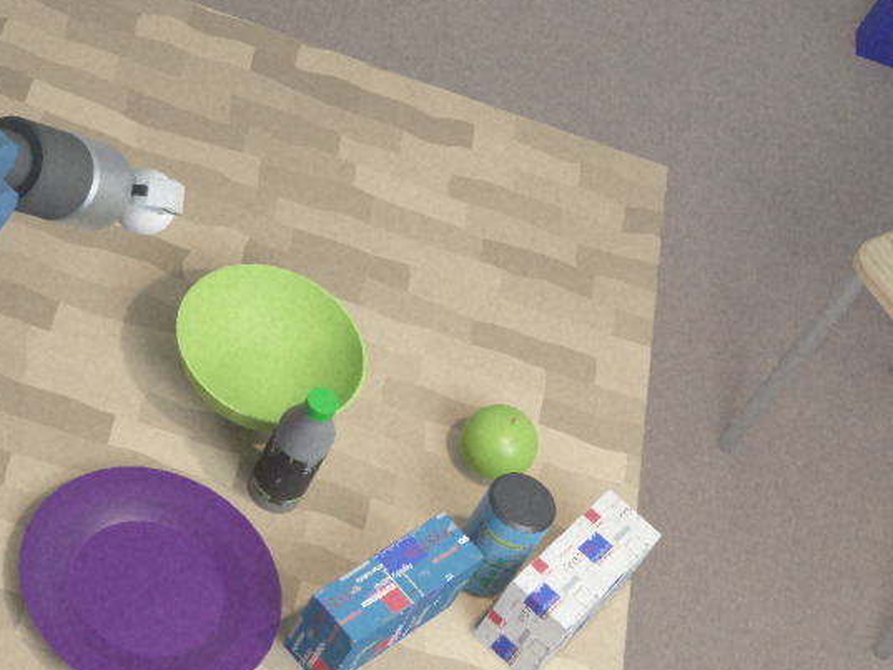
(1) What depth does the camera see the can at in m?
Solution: 2.26 m
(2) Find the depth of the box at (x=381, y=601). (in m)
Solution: 2.2 m
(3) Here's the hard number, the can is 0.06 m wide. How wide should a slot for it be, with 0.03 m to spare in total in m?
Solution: 0.09 m
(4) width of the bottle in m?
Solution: 0.05 m
